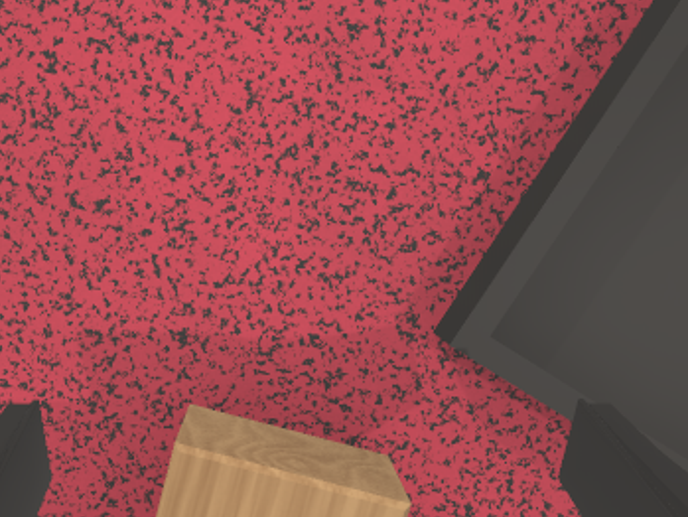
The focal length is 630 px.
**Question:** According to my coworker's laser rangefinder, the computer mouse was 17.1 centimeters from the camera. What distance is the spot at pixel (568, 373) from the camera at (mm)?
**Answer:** 145 millimetres.

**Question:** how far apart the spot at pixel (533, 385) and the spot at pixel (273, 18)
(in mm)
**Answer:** 93 millimetres.

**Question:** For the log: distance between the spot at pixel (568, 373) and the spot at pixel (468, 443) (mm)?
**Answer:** 26 millimetres.

